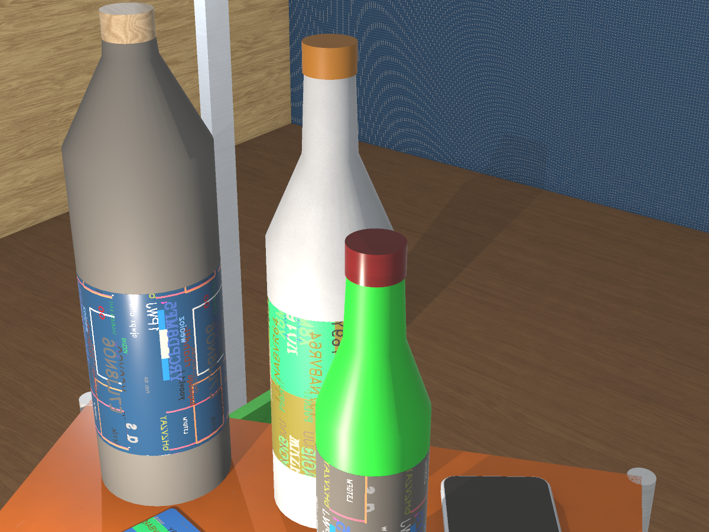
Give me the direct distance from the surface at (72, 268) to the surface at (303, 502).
3.167m
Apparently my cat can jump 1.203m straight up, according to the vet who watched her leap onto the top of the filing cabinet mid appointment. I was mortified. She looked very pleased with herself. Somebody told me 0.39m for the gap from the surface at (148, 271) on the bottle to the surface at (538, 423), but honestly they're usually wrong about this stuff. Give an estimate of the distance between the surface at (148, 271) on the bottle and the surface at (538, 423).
2.374m
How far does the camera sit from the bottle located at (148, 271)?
0.615m
